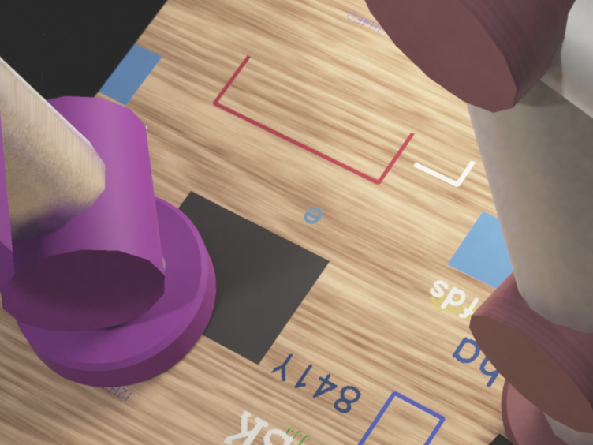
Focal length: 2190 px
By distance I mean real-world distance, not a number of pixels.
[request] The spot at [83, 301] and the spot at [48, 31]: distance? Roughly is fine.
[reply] 1.4 m
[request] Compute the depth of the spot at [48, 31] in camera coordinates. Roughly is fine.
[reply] 2.8 m
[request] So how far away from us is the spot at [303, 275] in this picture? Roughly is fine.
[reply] 1.56 m
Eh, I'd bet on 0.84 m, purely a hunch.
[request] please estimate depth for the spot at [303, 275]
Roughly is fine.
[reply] 1.56 m
